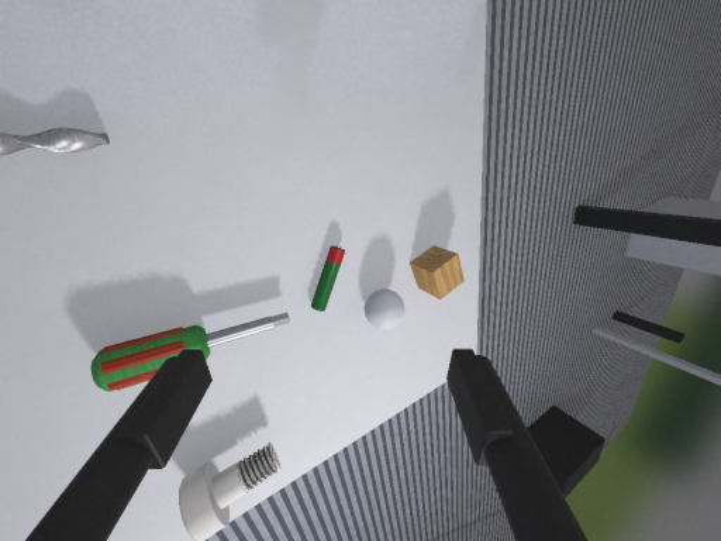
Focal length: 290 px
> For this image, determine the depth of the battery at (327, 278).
Around 18.9 centimeters
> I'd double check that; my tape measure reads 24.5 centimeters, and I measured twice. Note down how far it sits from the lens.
24.5 centimeters
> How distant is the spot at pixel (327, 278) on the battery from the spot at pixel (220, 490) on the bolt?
Around 19.3 centimeters
